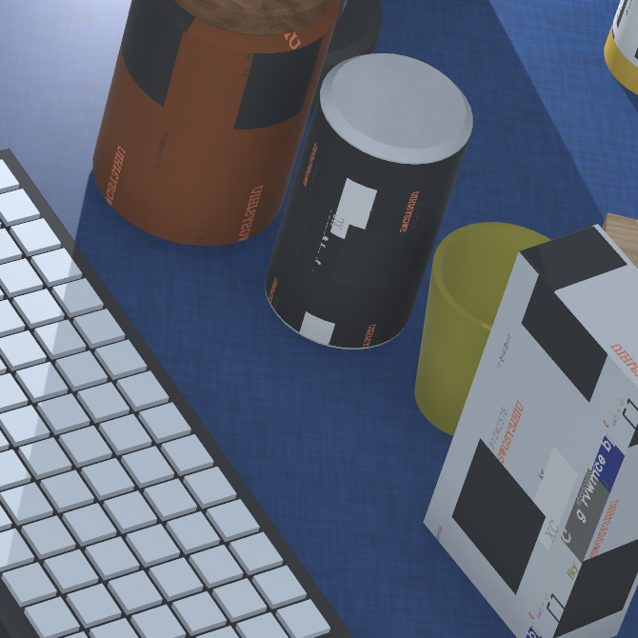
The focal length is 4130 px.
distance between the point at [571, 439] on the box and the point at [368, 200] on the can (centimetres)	16
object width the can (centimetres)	7
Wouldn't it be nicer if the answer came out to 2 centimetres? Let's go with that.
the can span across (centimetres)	7
